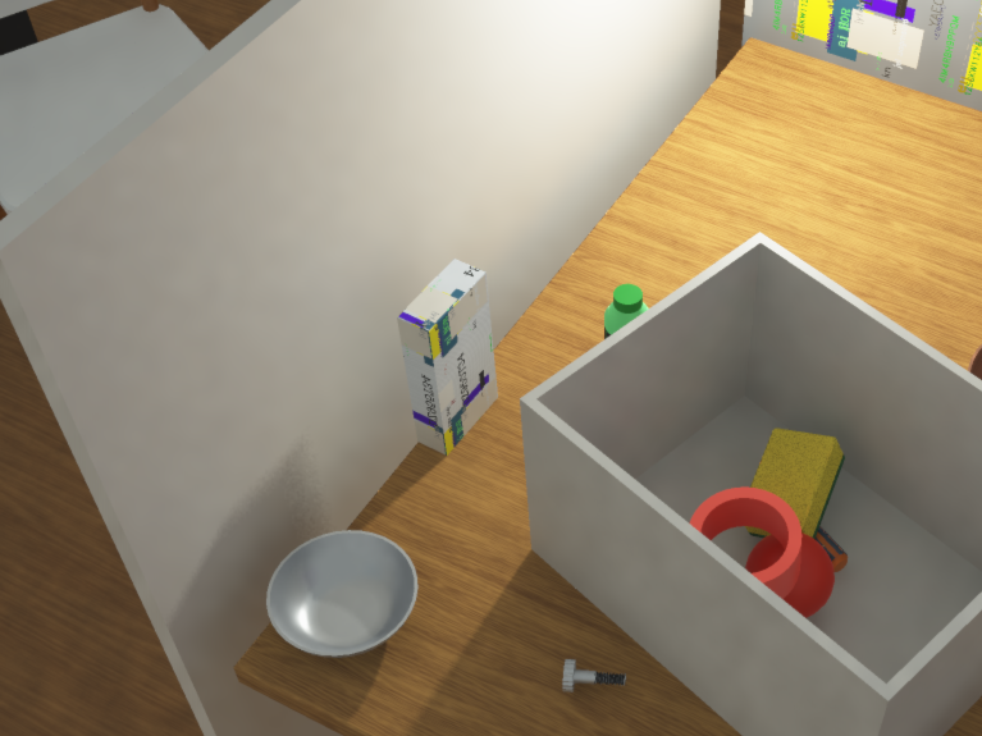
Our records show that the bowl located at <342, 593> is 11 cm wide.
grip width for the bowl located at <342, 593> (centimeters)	11
